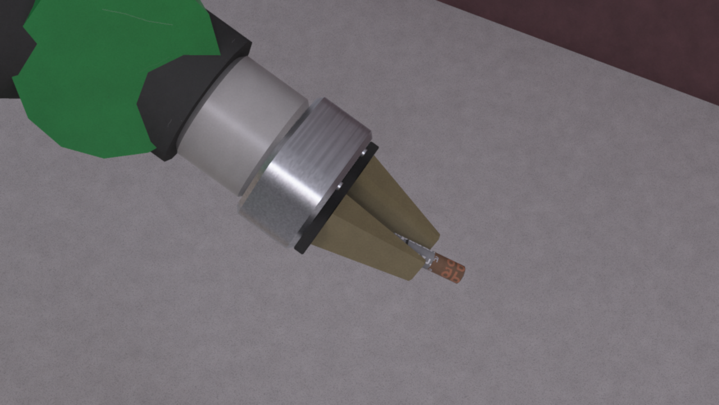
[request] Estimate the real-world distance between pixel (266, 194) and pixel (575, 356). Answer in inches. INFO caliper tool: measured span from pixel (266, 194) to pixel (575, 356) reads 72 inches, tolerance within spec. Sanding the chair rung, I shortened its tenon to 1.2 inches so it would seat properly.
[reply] 72 inches
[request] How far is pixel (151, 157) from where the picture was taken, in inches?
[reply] 126.8 inches
